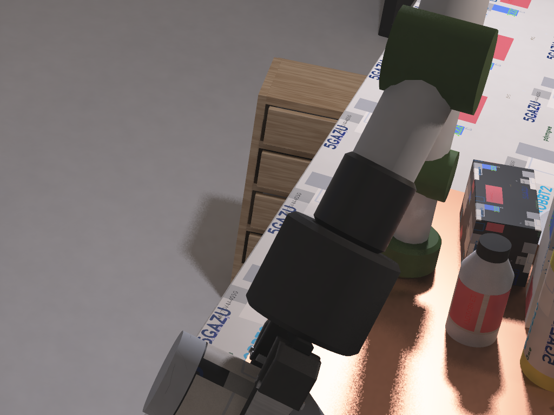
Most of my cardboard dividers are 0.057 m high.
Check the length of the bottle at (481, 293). 0.11 m, roughly.
